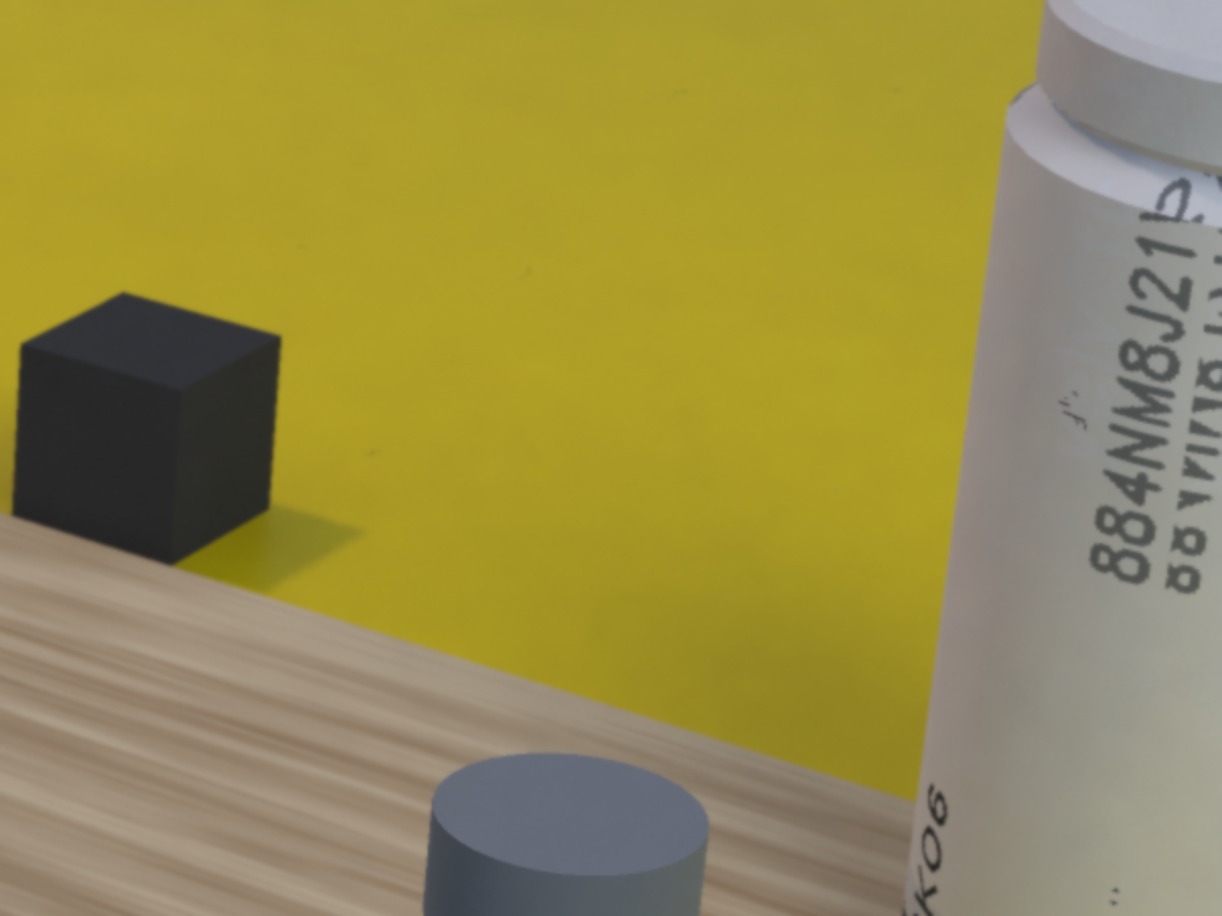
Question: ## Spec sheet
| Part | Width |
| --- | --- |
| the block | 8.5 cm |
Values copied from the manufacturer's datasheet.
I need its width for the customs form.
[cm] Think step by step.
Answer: Real size = 8.5 cm (your figure)
There's nothing to calculate: the width is 8.5 cm.
